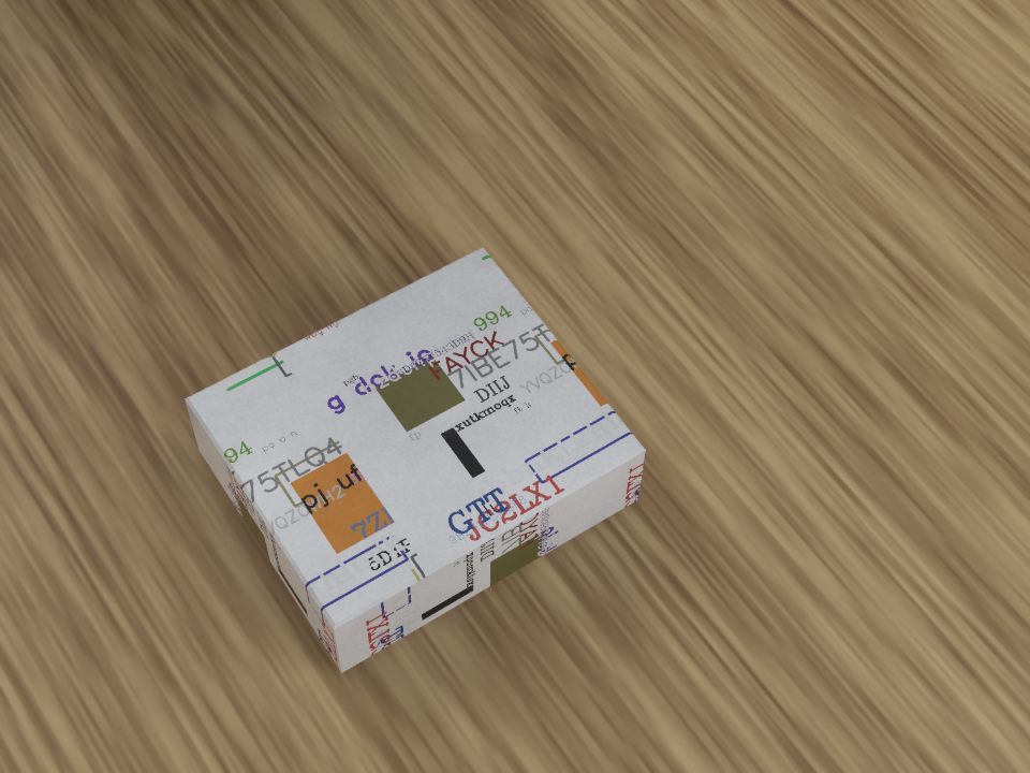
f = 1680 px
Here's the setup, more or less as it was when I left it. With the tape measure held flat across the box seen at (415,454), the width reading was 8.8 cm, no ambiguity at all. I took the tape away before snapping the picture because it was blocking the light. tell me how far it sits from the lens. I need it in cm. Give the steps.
True span = 8.8 cm, as given
Endpoints: (256, 540), (569, 356)
Span in pixels = √((569 - 256)² + (540 - 356)²) = 363 px
Distance = focal length · true span / span in pixels = 1680 · 8.8 / 363 = 40.7 cm
